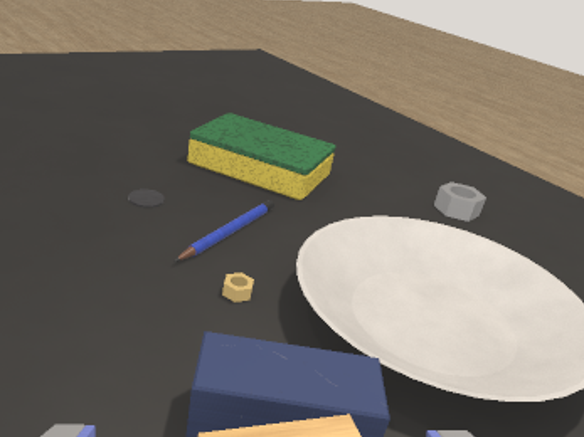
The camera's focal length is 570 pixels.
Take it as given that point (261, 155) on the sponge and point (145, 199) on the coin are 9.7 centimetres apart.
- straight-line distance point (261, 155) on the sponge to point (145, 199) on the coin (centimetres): 9.7
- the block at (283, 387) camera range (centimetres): 22.2
